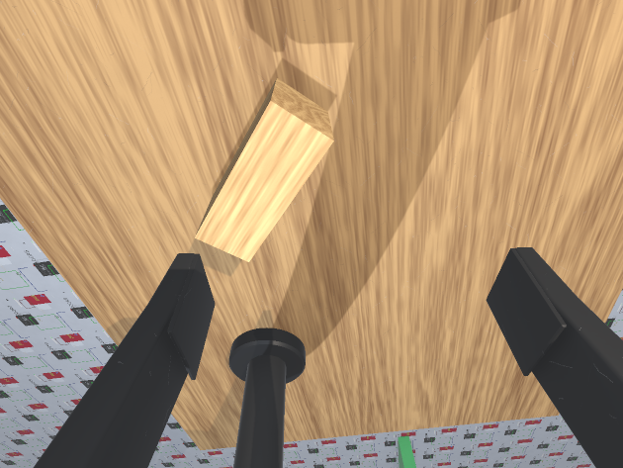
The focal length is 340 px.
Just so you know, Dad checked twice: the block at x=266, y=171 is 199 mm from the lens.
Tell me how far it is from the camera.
199 mm
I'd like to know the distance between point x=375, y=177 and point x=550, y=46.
133 mm
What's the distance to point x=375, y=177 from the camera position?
264 mm
